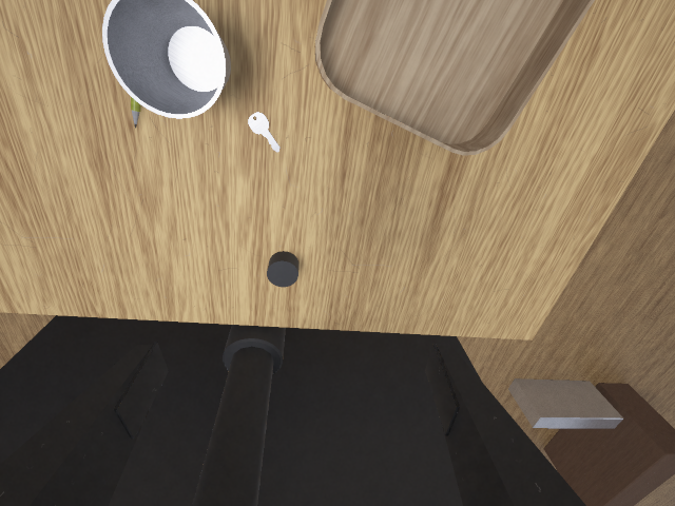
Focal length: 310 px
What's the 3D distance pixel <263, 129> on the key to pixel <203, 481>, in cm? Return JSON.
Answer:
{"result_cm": 36}
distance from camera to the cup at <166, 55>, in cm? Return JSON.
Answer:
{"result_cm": 28}
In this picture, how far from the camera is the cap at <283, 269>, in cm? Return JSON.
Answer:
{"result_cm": 39}
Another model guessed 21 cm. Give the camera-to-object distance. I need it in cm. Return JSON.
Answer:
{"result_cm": 39}
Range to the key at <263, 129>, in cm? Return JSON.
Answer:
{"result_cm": 33}
